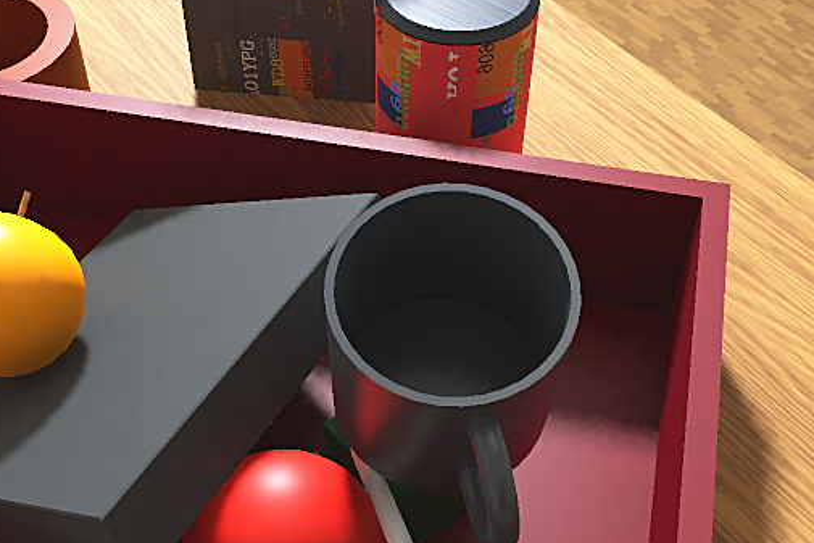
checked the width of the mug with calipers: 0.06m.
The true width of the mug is 0.06m.
